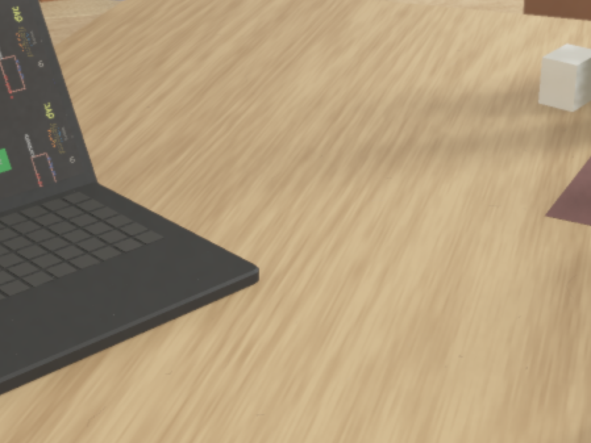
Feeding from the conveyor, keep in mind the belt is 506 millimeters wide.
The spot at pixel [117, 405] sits 813 millimeters from the camera.
